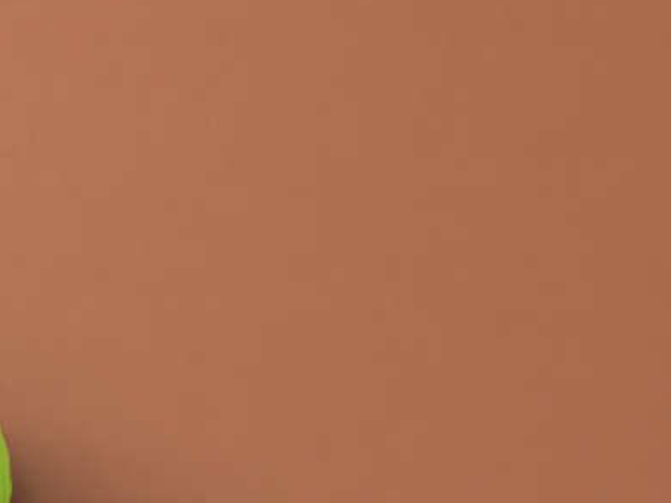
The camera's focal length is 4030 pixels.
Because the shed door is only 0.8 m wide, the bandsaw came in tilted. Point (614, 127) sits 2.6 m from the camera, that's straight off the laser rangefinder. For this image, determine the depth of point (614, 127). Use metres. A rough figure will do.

That's 2.6 m.

